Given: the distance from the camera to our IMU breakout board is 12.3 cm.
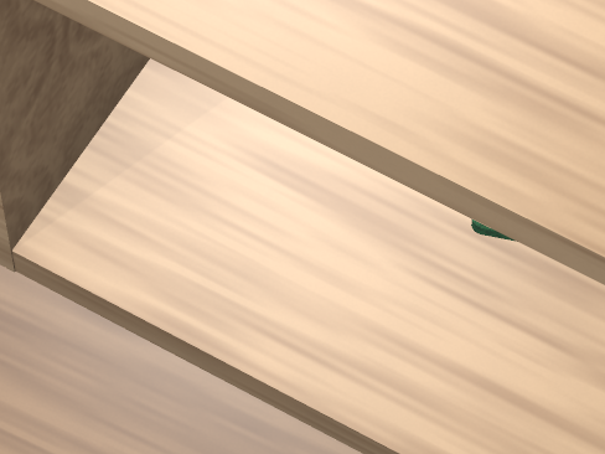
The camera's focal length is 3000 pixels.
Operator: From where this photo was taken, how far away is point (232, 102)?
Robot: approx. 92.6 cm
